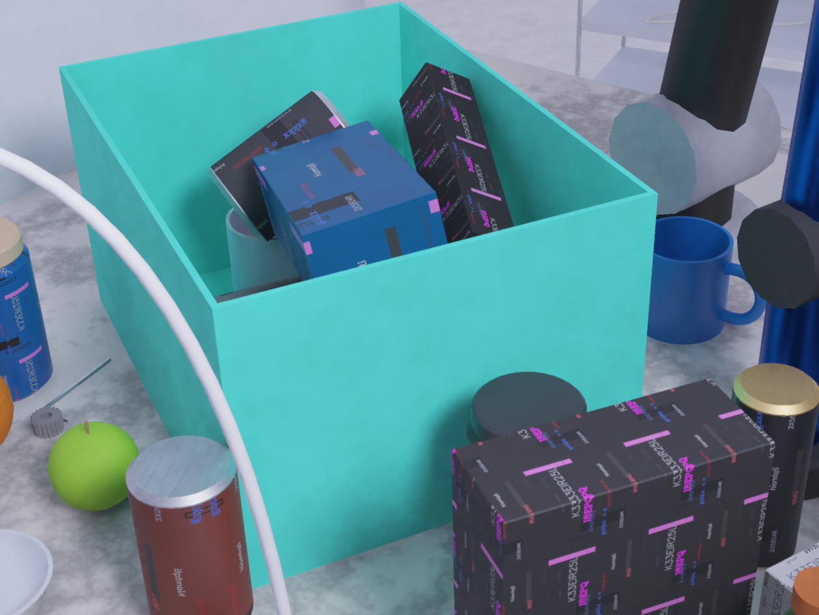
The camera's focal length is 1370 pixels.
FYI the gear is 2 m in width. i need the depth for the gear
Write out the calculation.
2 m can't be right, so I'll go by the picture.
Actual size: about 2.3 cm
Opposite edges: (32, 426), (63, 419)
Size in the image = sqrt((63 - 32)^2 + (426 - 419)^2) = 32 px
Distance from the camera = focal length * actual size / size in the image = 1370 * 2.3 / 32 = 98.5 cm
